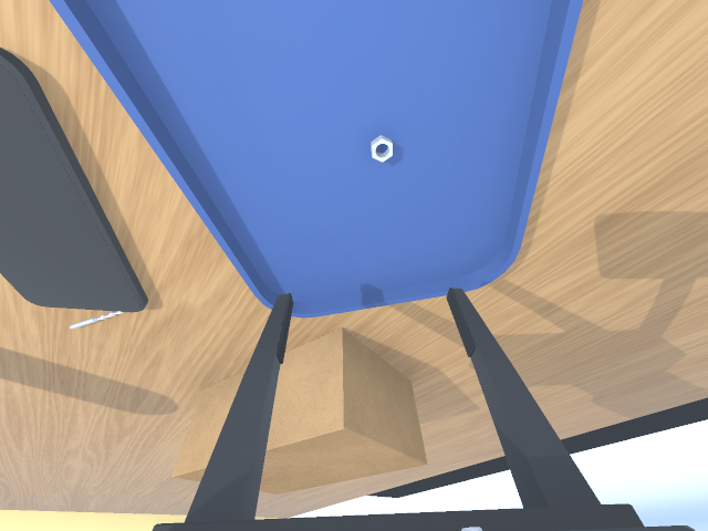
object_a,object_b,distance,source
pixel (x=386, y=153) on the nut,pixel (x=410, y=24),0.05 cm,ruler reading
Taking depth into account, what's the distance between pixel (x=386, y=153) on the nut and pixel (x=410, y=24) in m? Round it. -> About 0.05 meters, going by the photo. Is 0.05 cm a typo?
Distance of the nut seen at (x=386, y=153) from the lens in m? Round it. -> 0.13 meters
